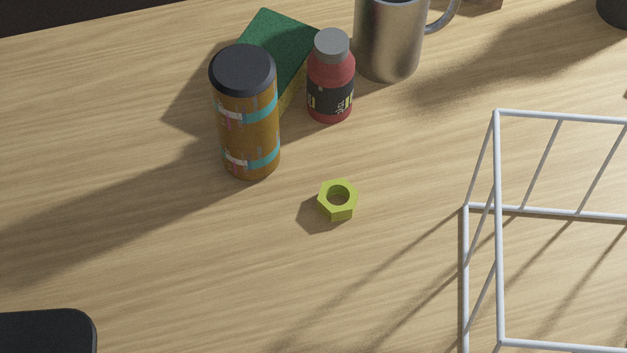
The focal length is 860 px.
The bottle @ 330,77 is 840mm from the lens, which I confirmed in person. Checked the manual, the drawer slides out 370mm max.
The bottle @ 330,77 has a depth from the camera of 840mm.
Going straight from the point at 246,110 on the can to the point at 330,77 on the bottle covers 116mm.
